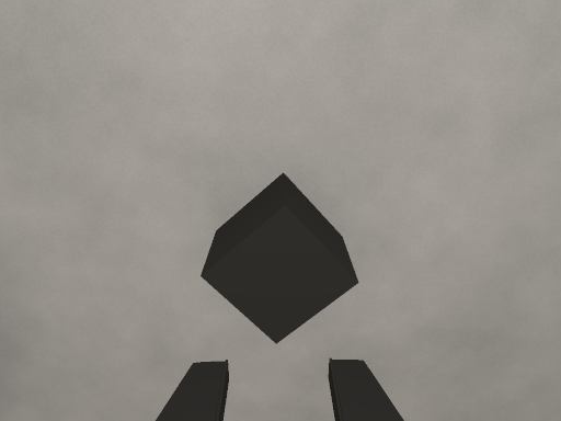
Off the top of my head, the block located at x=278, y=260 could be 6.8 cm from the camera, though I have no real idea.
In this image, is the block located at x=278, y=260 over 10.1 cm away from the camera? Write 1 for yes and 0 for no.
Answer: 1
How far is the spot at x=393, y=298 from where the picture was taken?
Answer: 20.2 cm
